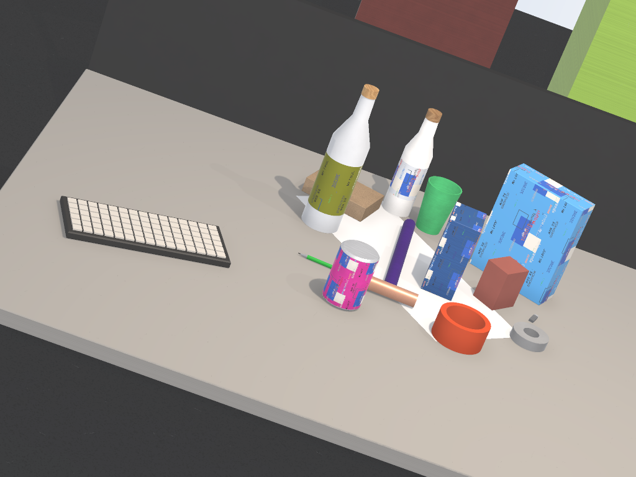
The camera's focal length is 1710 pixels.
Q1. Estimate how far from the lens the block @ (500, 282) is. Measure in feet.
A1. 10.6

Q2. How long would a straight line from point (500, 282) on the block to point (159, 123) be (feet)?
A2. 2.6

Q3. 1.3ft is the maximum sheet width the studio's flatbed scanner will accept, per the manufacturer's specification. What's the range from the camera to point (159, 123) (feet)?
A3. 11.5

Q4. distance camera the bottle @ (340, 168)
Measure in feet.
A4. 10.7

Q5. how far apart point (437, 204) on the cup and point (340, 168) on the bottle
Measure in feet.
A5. 0.9

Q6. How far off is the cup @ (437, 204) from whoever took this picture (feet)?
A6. 11.3

